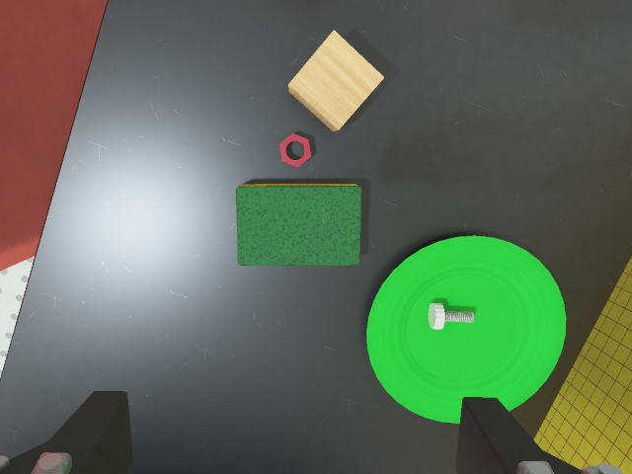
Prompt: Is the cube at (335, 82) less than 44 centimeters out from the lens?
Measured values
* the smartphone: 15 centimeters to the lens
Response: Yes

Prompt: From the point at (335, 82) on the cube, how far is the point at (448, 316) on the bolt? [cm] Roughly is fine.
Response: 23

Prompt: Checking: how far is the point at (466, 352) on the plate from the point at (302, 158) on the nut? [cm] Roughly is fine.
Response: 25

